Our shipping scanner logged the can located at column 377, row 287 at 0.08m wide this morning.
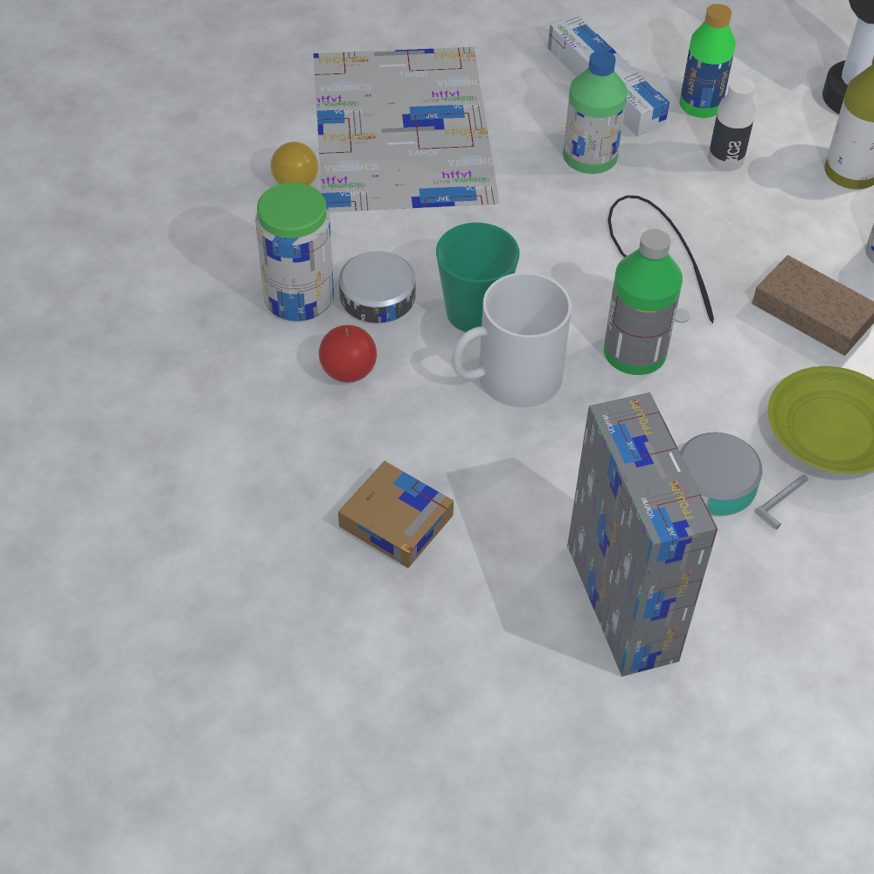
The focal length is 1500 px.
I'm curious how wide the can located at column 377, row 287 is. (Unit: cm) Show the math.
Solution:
True size ≈ 8.0 cm, as given
So the width is 8.0 cm.
